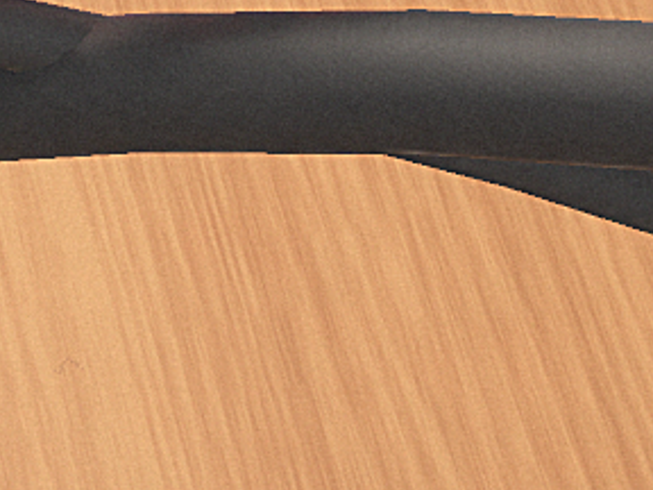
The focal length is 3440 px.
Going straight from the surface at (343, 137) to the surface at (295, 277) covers 28.2 cm.
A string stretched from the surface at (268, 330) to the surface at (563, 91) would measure 28.7 cm.
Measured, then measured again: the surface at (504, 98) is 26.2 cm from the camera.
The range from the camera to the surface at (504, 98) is 26.2 cm.
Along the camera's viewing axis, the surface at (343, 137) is 27 cm out.
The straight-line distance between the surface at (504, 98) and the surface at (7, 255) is 29.8 cm.
